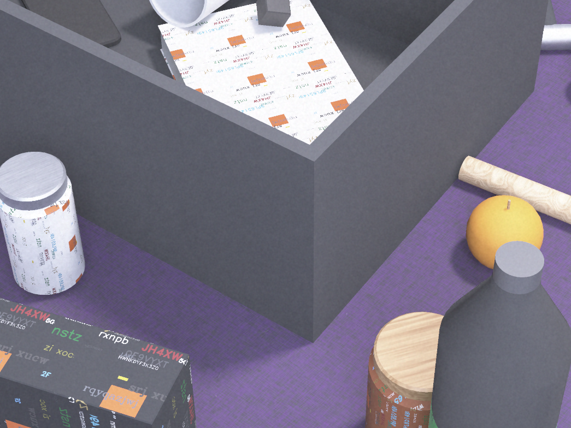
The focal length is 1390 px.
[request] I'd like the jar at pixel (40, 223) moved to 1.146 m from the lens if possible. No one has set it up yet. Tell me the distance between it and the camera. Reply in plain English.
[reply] 1.169 m, roughly.
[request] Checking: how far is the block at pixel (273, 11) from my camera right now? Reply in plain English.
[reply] Its depth is about 1.414 m.
